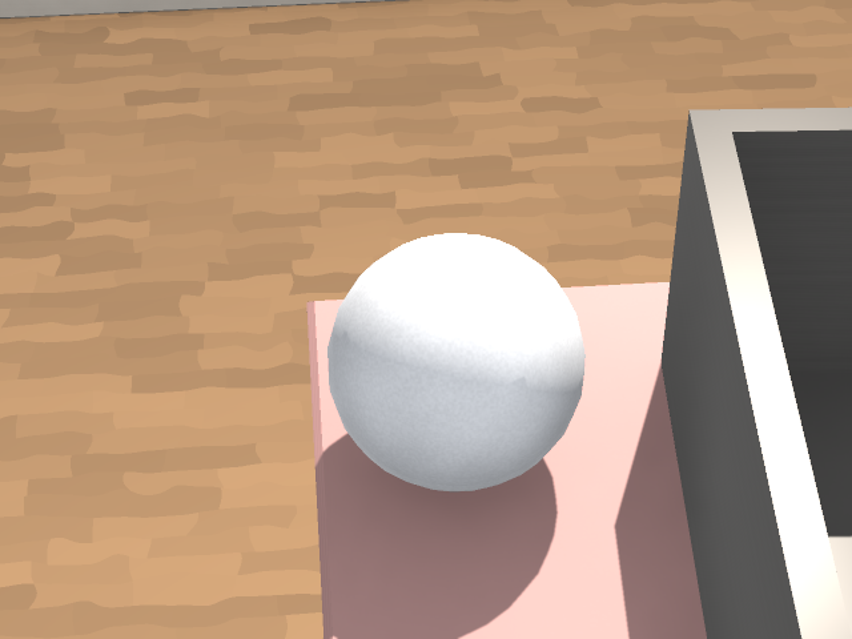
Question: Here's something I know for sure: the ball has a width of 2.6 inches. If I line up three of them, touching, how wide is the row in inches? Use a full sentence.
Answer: Going by the figure you gave, it's 7.8 inches.

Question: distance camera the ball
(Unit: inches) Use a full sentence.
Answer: The z-distance from the camera to the ball is 18.5 inches.

